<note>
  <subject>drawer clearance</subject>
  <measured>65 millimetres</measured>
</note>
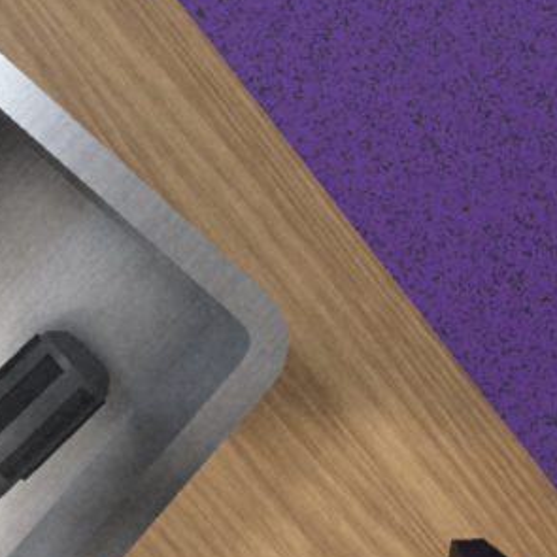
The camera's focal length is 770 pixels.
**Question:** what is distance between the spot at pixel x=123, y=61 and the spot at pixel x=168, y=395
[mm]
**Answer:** 83 millimetres

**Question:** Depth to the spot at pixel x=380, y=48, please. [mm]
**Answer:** 889 millimetres

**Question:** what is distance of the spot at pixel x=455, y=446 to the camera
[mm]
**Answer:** 208 millimetres

